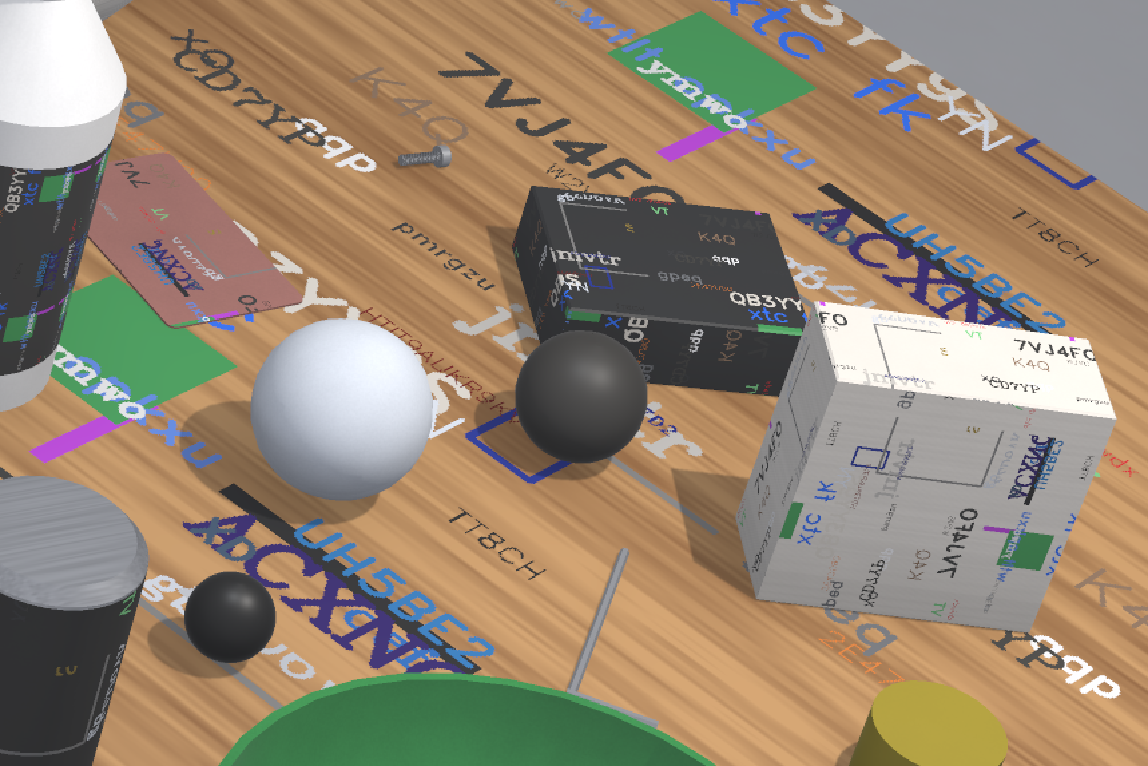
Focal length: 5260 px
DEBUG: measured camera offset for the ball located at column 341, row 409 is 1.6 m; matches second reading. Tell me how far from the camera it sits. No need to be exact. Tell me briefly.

The distance from the camera to the ball located at column 341, row 409 is 1.6 m.

